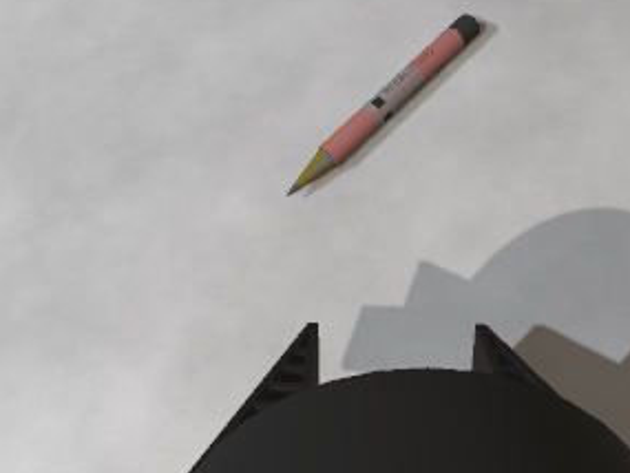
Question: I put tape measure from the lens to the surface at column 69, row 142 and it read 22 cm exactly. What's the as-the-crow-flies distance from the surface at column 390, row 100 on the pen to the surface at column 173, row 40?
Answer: approximately 8.5 cm

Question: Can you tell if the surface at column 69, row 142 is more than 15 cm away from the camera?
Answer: yes

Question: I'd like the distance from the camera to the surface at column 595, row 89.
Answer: approximately 19.2 cm

